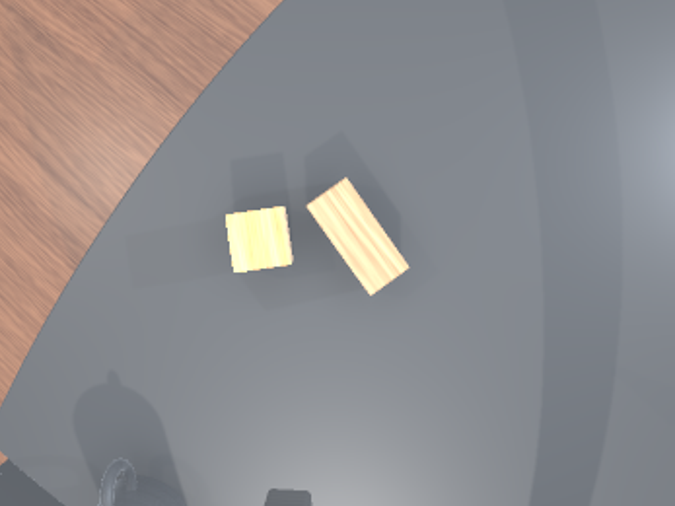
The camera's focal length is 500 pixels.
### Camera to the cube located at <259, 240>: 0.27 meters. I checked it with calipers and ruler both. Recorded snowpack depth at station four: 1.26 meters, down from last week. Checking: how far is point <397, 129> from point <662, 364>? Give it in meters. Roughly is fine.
About 0.27 meters.

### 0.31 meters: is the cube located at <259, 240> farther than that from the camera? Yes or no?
No.

